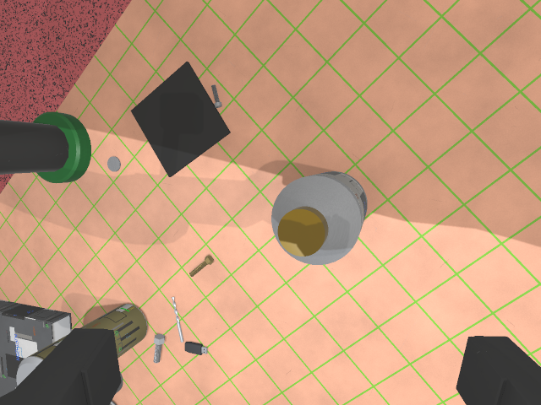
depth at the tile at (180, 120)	39 centimetres
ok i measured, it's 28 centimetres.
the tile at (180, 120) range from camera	28 centimetres
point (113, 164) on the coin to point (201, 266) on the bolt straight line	12 centimetres
